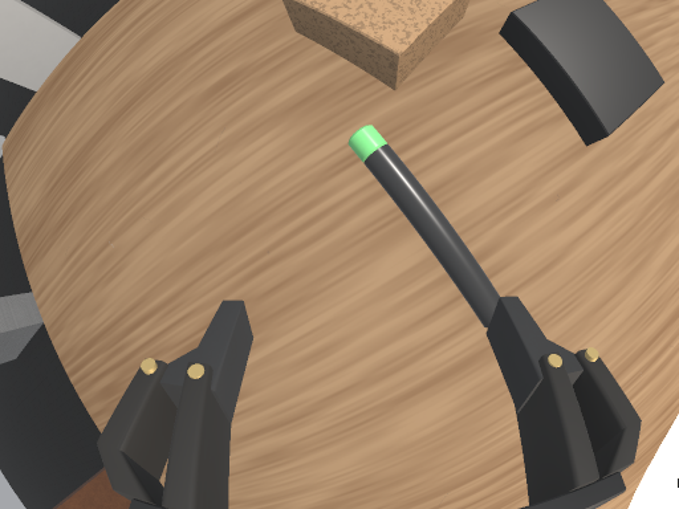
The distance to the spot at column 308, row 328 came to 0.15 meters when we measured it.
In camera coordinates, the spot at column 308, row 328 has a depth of 0.15 meters.
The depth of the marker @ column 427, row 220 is 0.13 meters.
